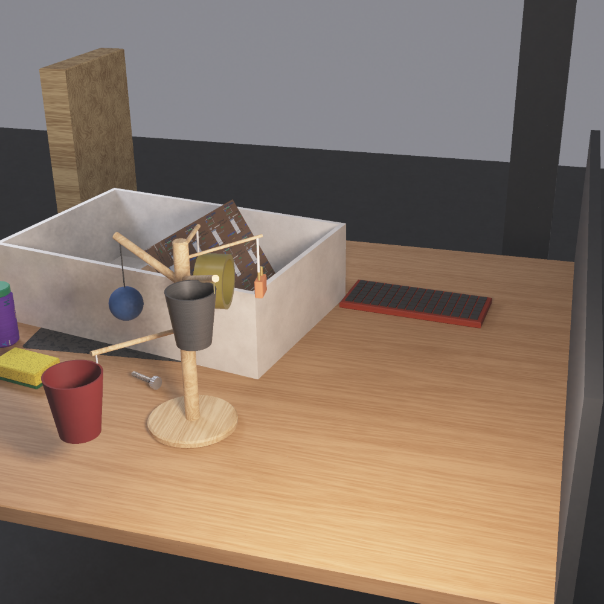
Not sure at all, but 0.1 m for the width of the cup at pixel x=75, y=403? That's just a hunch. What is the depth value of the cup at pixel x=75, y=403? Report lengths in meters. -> 1.28 m
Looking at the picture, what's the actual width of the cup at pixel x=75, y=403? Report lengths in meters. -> 0.08 m
